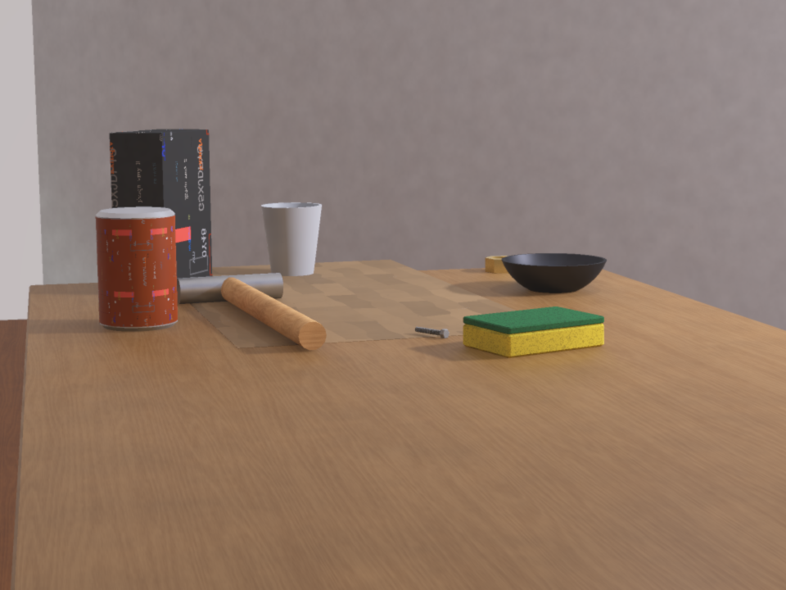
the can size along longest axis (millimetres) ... 115
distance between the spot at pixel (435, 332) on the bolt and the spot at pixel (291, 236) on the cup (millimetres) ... 430
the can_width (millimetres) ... 72
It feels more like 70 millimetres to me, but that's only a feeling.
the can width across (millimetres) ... 72
